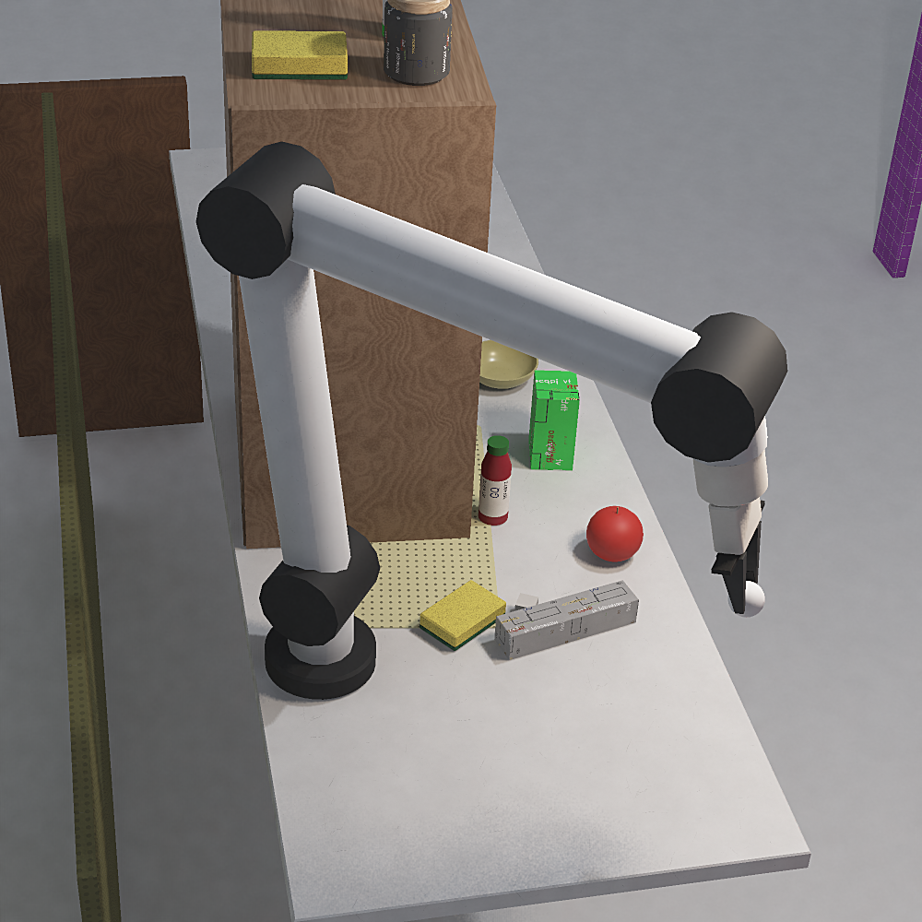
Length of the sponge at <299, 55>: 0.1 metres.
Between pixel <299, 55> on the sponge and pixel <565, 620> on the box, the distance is 0.7 metres.
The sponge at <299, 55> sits 1.9 metres from the camera.
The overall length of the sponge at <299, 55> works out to 0.1 metres.
